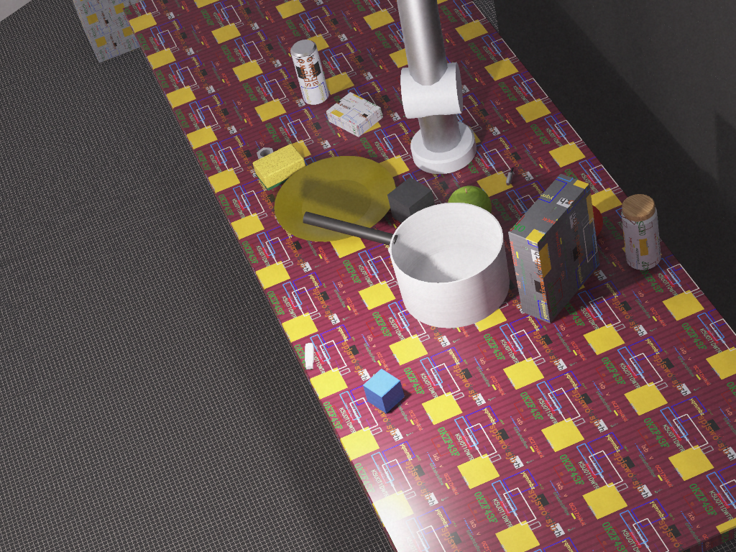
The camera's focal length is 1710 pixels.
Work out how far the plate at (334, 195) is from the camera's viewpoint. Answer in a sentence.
I'd estimate 3.28 metres.

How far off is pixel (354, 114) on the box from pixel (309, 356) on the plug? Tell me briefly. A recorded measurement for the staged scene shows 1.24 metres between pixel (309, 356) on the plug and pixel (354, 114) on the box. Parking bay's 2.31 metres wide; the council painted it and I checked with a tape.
1.24 metres

